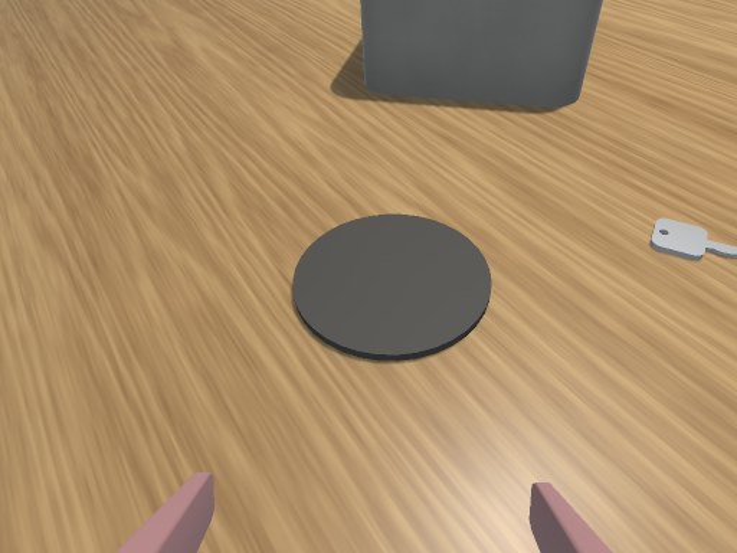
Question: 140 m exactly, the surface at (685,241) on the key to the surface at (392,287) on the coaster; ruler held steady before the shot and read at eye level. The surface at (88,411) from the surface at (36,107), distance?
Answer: About 278 millimetres

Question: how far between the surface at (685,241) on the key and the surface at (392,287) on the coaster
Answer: It looks closer to 137 millimetres, so I'd double-check that 140 m.

